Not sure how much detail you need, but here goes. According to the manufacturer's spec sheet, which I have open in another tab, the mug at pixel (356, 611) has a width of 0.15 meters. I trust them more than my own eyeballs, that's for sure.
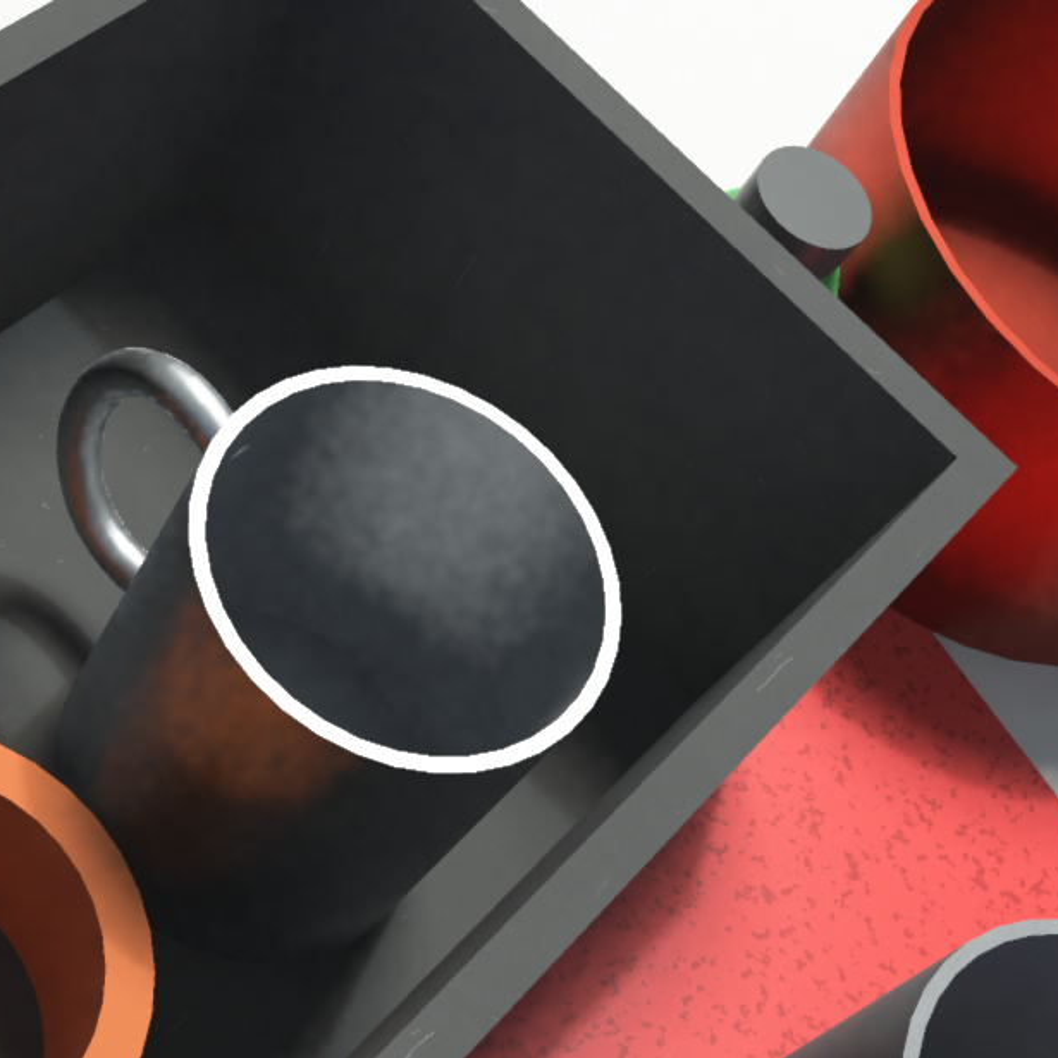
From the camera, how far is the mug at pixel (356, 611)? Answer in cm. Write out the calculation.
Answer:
Physical size = 15.0 cm (given)
Edges: (90, 654), (613, 657)
Apparent size = √((613 − 90)² + (657 − 654)²) = 523 px
Focal length ≈ 2390 px
Depth = focal length × physical size / apparent size = 2390 × 15.0 / 523 = 68.5 cm
